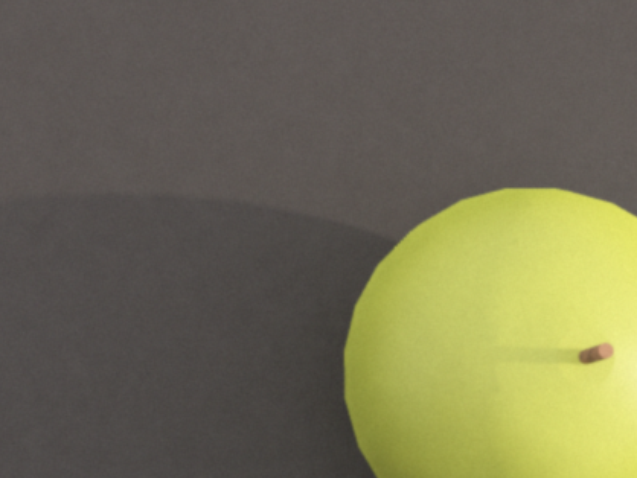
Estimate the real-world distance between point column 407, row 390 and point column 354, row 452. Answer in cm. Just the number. 5
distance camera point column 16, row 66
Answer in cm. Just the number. 34.7
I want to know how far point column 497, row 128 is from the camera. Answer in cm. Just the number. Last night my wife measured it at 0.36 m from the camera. 36
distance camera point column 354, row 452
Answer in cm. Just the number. 34.4
